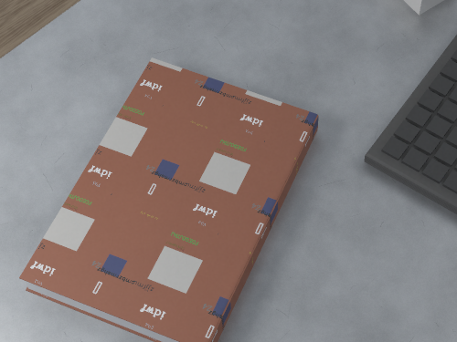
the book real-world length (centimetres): 22
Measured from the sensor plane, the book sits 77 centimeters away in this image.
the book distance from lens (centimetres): 77
